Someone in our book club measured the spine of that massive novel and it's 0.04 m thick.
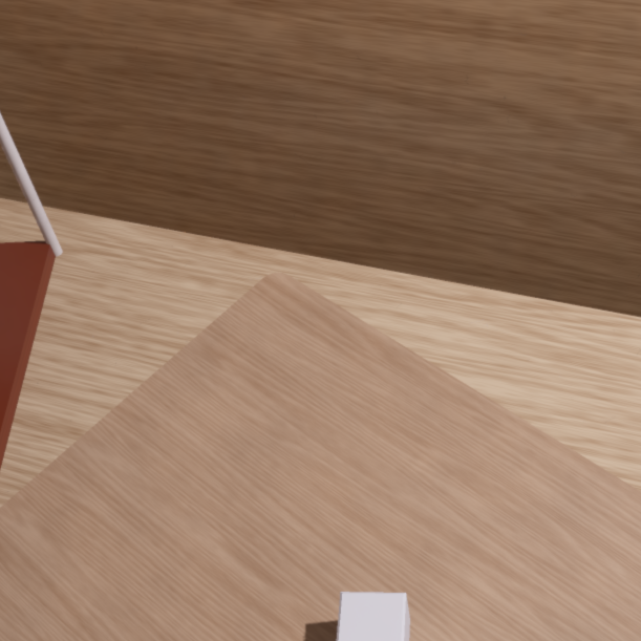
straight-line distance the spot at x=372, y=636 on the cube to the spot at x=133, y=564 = 0.17 m
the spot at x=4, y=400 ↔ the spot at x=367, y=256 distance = 0.43 m
